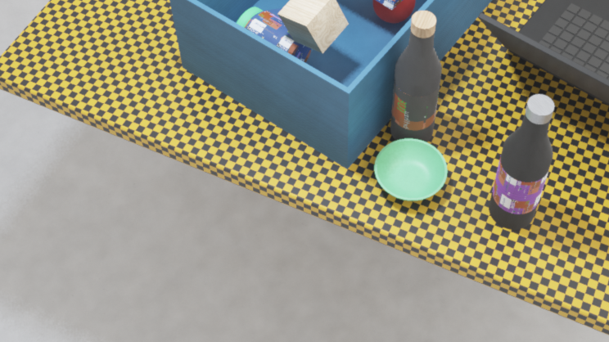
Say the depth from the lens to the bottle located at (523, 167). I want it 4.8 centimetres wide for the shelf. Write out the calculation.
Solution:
Actual size ≈ 5.7 cm
Opposite edges: (501, 154), (548, 168)
Size in the image = √((548 − 501)² + (168 − 154)²) = 49 px
Focal length ≈ 950 px
Depth = focal length × actual size ÷ size in the image = 950 × 5.7 ÷ 49 = 110.5 cm
